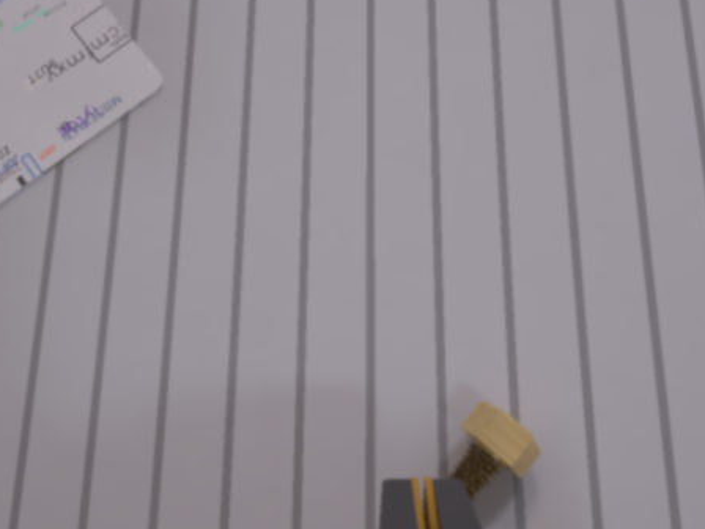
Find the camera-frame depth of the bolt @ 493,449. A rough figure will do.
12 cm.
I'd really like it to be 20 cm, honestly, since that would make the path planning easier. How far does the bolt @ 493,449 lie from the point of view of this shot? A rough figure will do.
12 cm.
